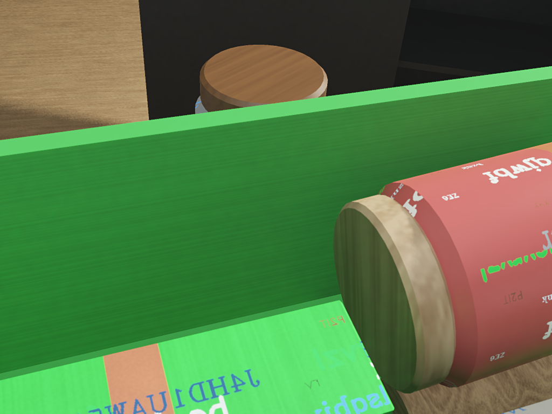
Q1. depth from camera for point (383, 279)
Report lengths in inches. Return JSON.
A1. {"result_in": 8.8}

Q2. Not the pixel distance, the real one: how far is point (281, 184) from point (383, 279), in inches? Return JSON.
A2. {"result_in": 2.7}

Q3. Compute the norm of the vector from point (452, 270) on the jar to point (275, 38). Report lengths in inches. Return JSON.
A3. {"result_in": 33.8}

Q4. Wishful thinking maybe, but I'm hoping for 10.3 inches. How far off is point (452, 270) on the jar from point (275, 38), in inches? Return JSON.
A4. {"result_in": 33.8}

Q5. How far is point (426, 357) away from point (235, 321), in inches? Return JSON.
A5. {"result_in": 5}

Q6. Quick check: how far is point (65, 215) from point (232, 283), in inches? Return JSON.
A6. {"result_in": 3.5}

